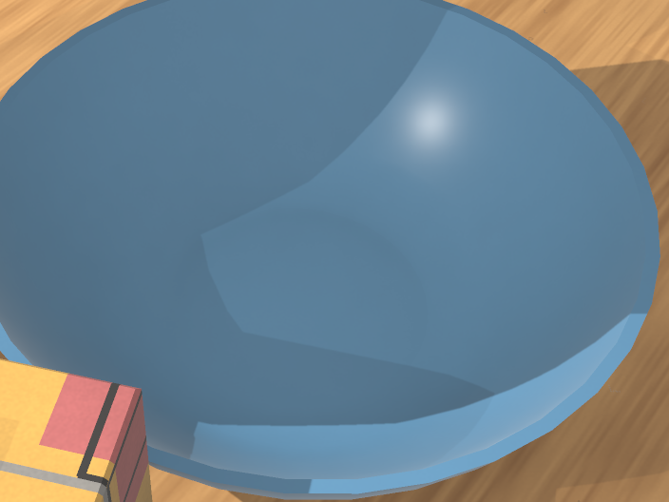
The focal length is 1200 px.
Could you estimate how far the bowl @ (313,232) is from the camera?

0.318 m from the camera.

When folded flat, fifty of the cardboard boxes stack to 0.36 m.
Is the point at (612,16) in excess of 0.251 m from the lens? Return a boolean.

true

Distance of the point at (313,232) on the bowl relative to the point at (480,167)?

Close to 0.046 m.

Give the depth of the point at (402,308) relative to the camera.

It's 0.304 m away.

